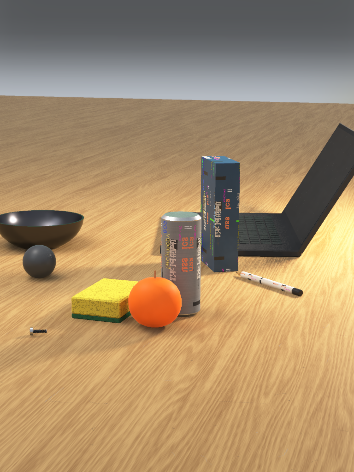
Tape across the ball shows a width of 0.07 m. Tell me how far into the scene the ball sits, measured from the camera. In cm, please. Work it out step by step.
True size ≈ 7.0 cm, as given
Endpoints: (22, 261), (56, 261)
Apparent size = 56 - 22 = 34 px
Focal length ≈ 940 px
Depth = focal length × true size / apparent size = 940 × 7.0 / 34 = 193.5 cm
